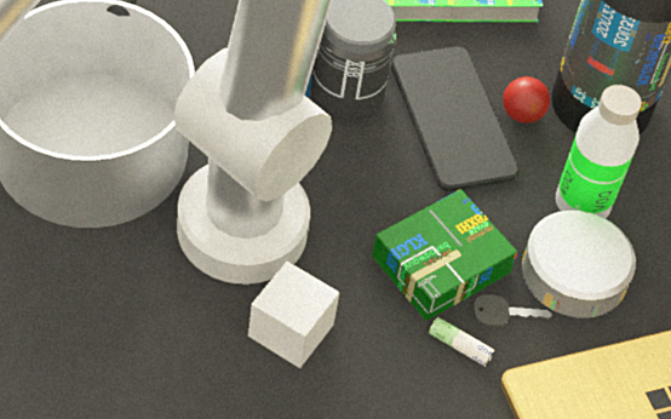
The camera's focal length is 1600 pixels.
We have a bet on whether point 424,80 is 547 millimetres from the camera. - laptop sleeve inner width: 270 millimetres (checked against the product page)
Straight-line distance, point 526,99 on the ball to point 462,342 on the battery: 240 millimetres.
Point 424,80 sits 1416 millimetres from the camera.
